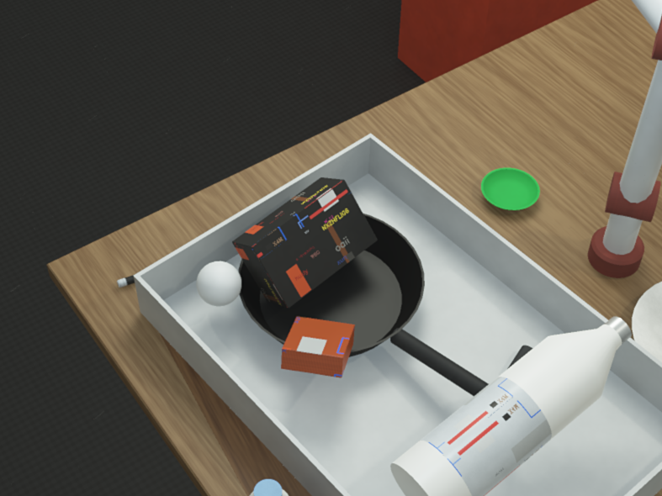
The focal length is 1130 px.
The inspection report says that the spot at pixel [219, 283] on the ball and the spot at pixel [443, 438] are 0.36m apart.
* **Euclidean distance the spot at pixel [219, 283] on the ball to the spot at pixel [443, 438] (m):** 0.36
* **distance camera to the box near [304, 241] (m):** 1.43
